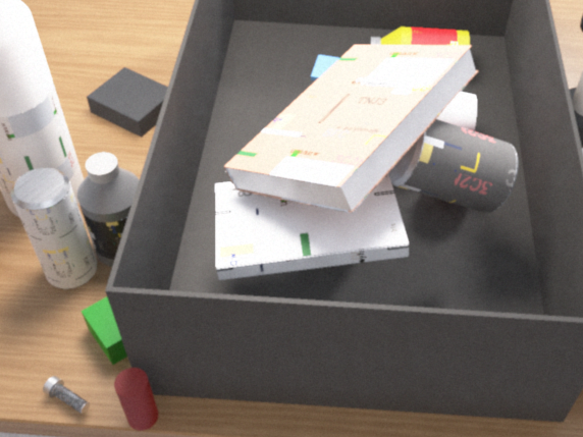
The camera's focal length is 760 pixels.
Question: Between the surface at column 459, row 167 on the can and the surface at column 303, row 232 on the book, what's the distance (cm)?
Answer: 16 centimetres

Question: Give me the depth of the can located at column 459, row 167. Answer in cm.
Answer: 71 centimetres

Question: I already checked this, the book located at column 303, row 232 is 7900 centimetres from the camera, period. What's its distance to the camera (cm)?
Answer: That 7900 centimetres doesn't fit this picture. I'd estimate 70.1 centimetres.

